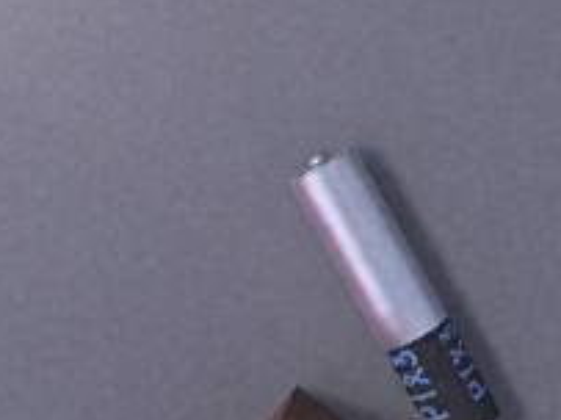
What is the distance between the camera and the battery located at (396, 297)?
0.233 meters.
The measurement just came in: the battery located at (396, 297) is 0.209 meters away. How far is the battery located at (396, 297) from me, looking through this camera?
0.209 meters.
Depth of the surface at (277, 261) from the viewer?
0.22 meters.
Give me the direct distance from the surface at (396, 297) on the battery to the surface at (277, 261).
0.019 meters.
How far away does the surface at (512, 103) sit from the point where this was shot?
0.213 meters.
